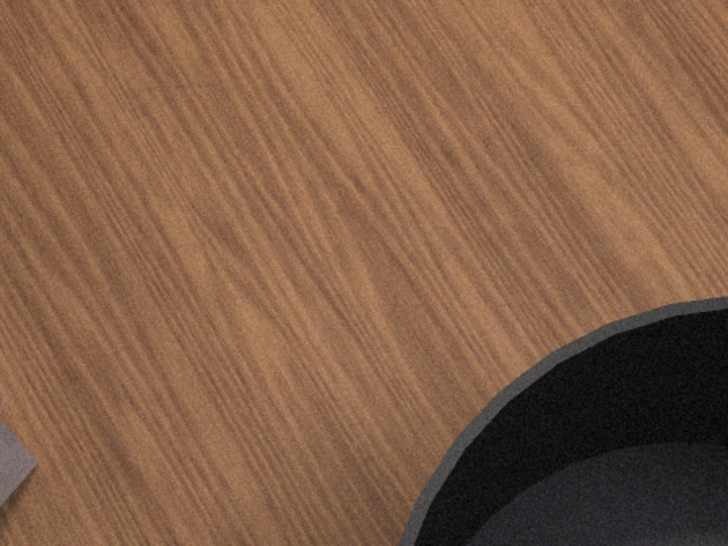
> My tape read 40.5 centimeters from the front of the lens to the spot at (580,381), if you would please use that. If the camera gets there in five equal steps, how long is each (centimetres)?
8.1
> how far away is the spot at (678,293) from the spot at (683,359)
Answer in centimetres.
10.9
